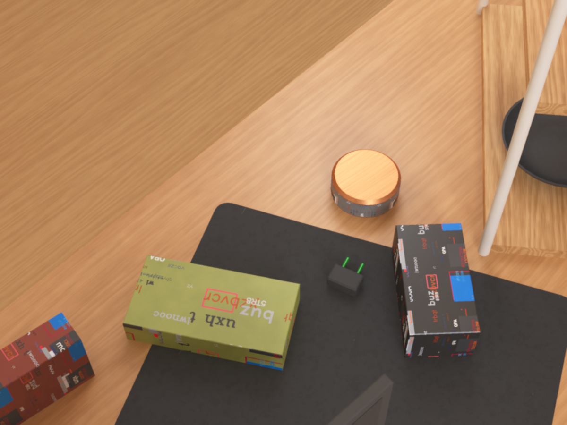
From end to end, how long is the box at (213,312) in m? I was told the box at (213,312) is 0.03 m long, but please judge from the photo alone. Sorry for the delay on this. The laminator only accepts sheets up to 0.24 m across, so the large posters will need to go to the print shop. 0.182 m
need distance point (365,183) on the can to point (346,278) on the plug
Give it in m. 0.128 m
